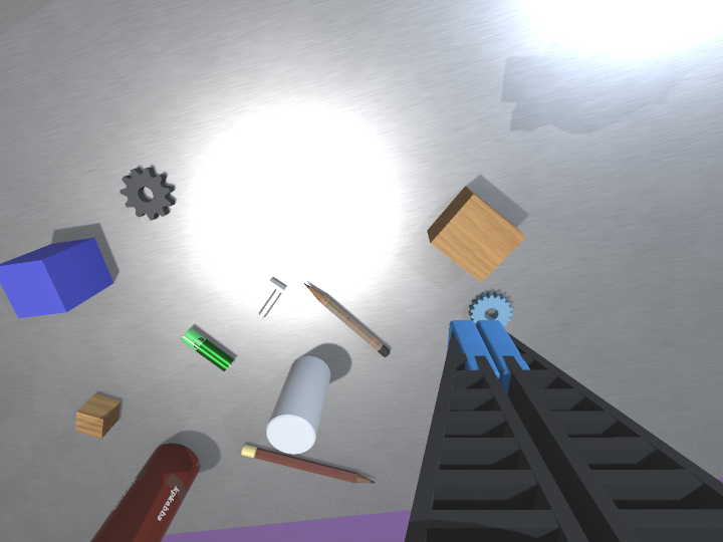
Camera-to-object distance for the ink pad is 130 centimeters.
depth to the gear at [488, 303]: 34 centimeters.
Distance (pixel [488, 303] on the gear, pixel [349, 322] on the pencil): 12 centimeters.
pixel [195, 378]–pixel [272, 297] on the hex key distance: 13 centimeters.
